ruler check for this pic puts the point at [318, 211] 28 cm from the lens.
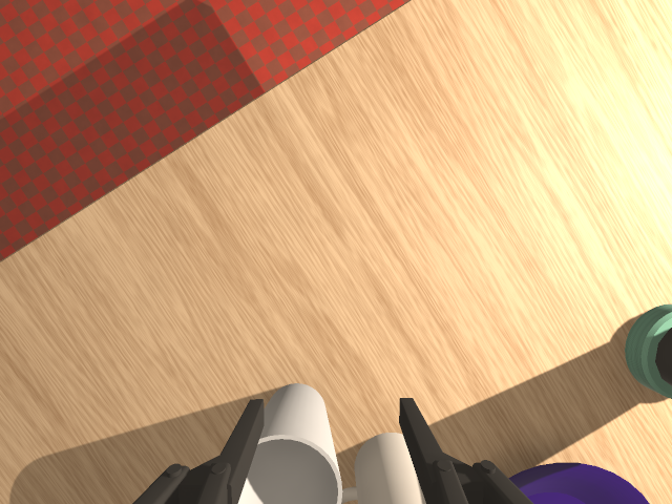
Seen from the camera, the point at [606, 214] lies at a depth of 29 cm.
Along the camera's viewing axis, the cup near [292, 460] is 27 cm out.
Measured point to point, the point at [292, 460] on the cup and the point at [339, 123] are 28 cm apart.
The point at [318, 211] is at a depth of 28 cm.
